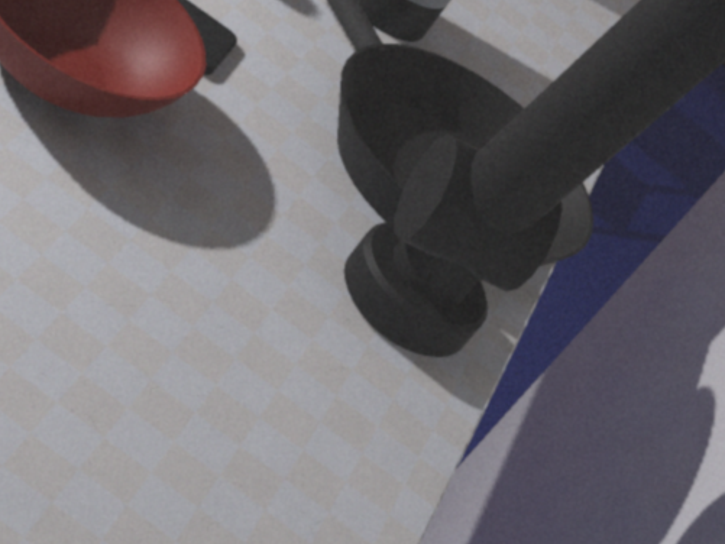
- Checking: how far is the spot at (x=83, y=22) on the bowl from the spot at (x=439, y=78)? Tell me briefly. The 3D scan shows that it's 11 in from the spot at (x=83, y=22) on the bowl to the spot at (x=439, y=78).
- 11 in, going by the figure you gave.
